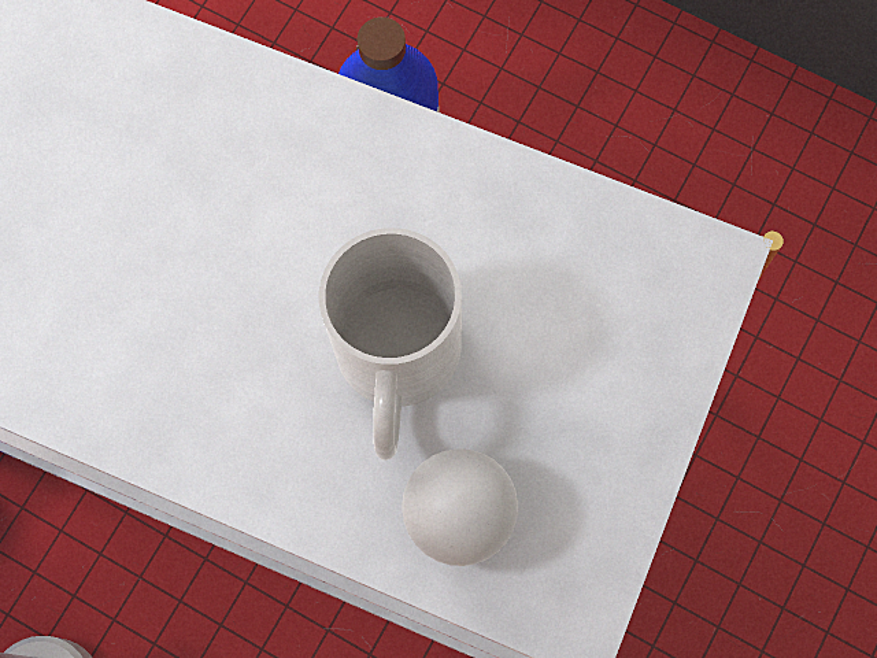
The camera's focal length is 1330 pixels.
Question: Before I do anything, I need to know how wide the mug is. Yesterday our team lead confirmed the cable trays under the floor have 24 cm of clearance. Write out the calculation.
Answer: Depth ≈ 62.7 cm
Edge pixels: (338, 359), (460, 316)
Size in pixels = √((460 − 338)² + (359 − 316)²) = 129 px
Physical size = depth × size in pixels ÷ focal length = 62.7 × 129 ÷ 1330 = 6.1 cm
